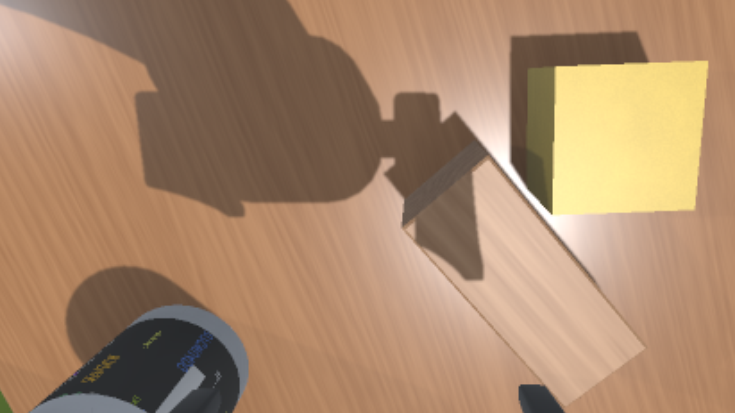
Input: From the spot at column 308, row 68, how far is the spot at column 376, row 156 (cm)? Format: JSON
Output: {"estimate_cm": 4.4}
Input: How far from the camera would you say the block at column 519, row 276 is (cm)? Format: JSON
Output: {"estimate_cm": 20.3}
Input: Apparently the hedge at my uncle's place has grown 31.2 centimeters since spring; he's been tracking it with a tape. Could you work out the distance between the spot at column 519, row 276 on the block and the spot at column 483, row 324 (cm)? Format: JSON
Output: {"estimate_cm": 6.5}
